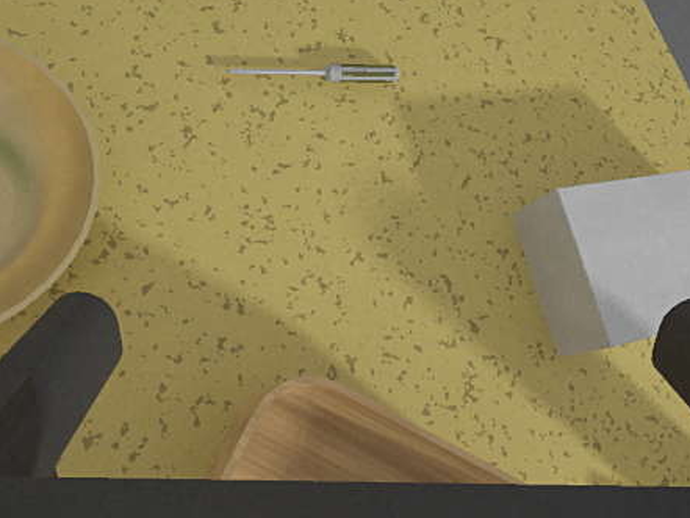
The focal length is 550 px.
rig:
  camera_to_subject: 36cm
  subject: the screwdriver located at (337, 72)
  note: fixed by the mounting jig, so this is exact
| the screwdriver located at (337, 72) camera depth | 36cm |
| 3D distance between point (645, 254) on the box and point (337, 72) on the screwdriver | 22cm |
